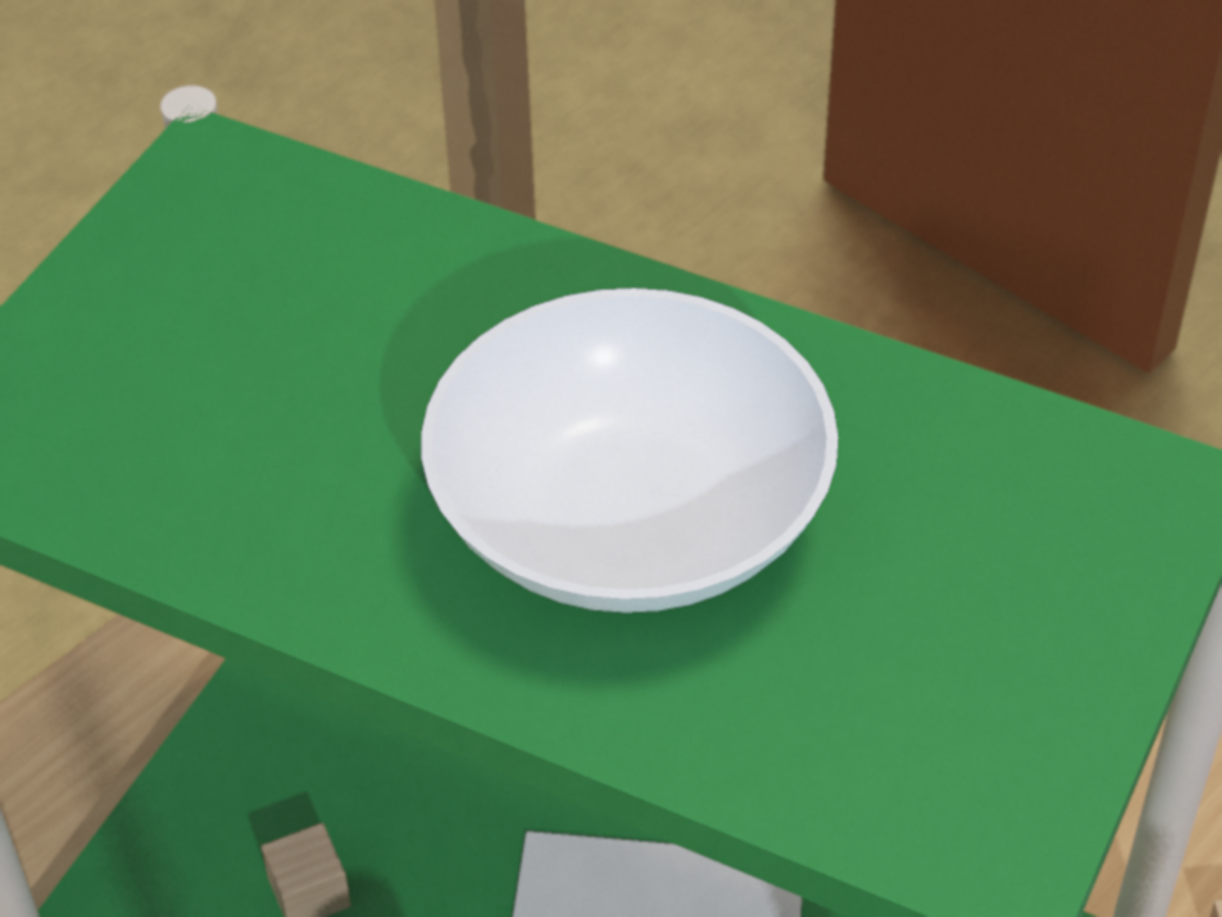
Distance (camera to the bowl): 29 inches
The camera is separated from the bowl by 29 inches.
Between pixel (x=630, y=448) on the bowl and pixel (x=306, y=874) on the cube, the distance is 11 inches.
